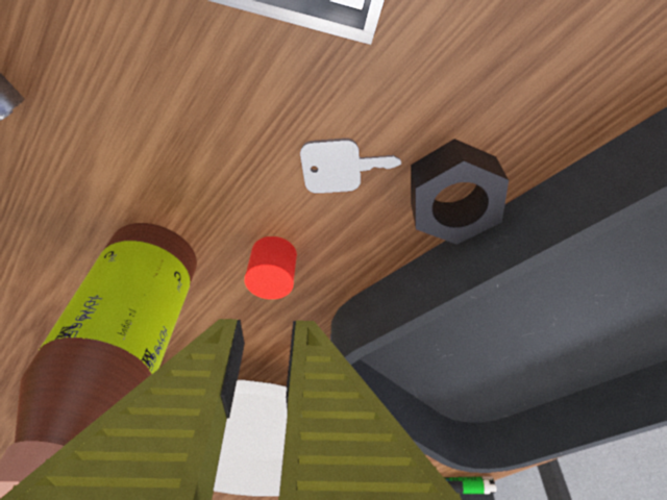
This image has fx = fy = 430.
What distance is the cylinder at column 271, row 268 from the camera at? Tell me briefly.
Around 8.4 inches.

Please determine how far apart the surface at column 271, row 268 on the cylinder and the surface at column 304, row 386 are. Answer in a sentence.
The distance is about 4.6 inches.

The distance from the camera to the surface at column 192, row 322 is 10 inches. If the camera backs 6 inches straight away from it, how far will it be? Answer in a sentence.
That comes to 16 inches.

